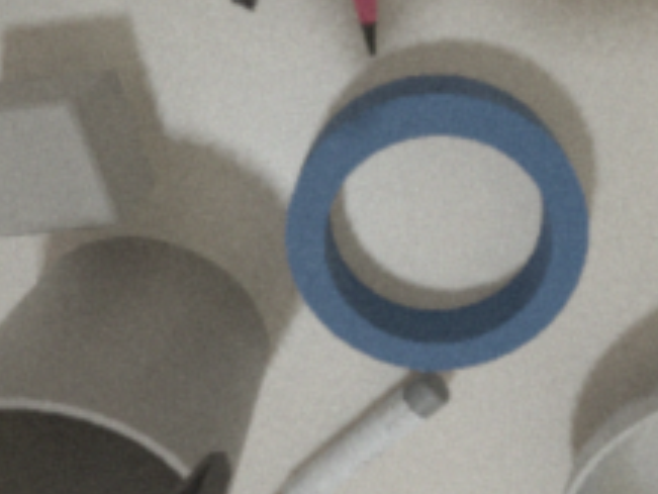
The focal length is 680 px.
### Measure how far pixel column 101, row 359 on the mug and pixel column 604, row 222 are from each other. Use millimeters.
172

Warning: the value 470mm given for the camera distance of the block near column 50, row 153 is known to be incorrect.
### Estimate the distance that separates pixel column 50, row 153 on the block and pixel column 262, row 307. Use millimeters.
92

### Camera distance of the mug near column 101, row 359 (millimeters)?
202

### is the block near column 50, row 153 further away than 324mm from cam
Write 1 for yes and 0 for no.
0

